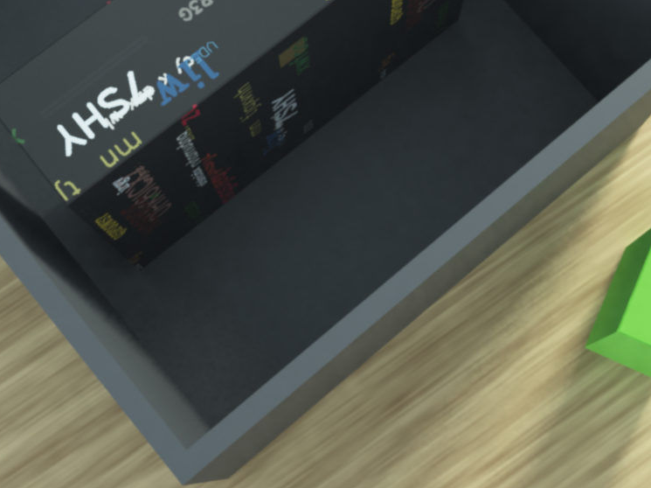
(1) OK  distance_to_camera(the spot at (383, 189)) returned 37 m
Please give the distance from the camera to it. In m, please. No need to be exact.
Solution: 37 m can't be right. It looks like about 0.64 m.
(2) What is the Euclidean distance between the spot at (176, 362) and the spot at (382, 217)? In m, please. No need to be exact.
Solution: 0.14 m
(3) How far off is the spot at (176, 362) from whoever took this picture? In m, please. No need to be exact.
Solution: 0.63 m
